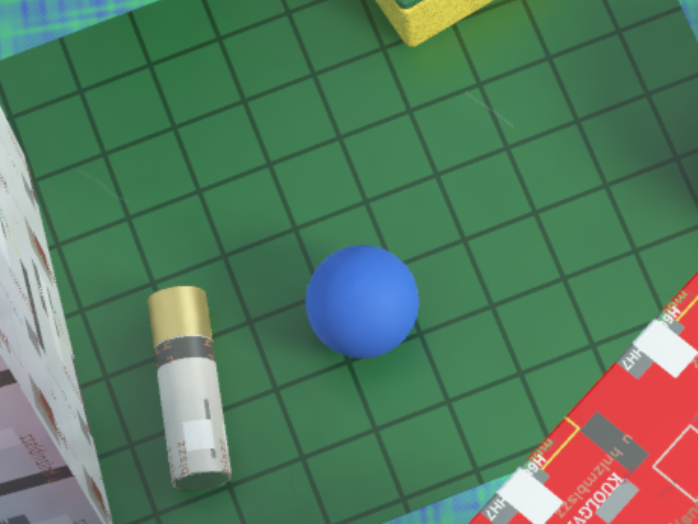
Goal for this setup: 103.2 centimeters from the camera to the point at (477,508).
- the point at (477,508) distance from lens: 104.1 centimeters.
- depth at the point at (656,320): 76.1 centimeters.
